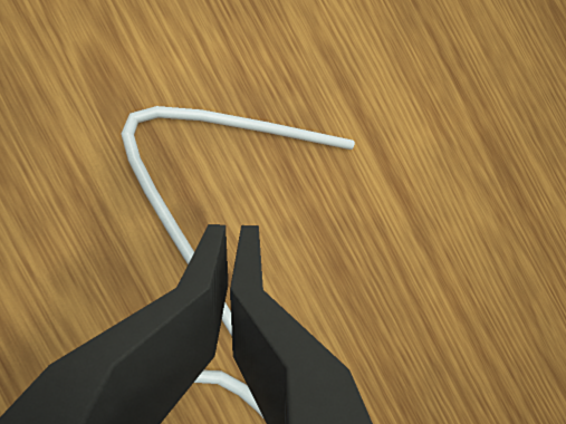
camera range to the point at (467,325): 10.1 inches
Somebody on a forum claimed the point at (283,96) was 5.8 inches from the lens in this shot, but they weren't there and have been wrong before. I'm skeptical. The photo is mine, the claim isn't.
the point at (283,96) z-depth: 9.2 inches
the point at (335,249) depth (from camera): 9.1 inches
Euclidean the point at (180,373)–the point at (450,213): 9.9 inches
